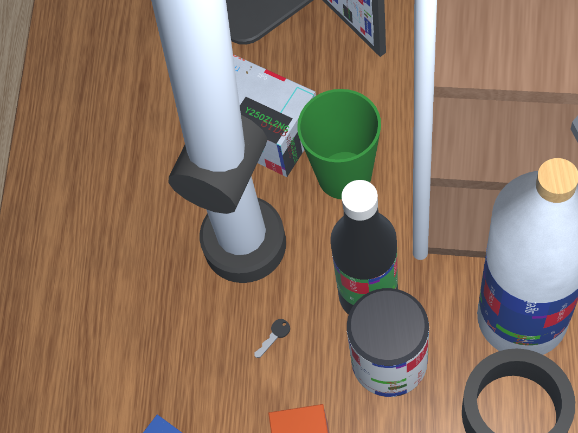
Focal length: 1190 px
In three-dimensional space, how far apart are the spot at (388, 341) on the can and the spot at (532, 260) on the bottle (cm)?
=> 17.4 cm.
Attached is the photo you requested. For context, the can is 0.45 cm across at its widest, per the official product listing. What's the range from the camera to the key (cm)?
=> 119.5 cm.
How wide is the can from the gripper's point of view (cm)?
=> It looks closer to 7 cm, so I'd double-check that 0.45 cm.
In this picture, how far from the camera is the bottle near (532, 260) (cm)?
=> 94.3 cm.
